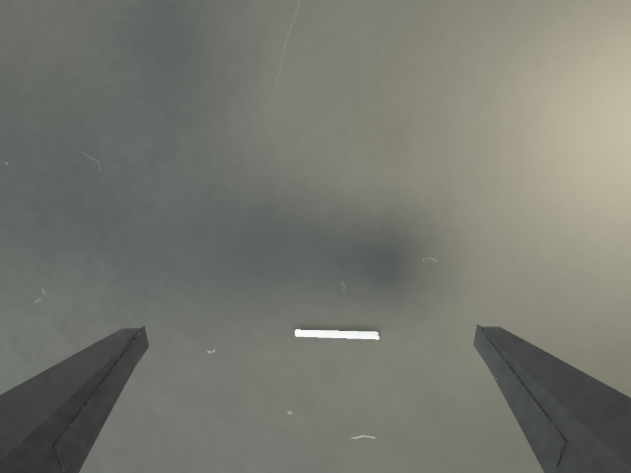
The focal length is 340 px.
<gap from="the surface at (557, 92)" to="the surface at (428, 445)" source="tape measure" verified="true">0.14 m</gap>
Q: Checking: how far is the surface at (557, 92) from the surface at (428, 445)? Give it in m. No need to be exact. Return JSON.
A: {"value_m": 0.14}
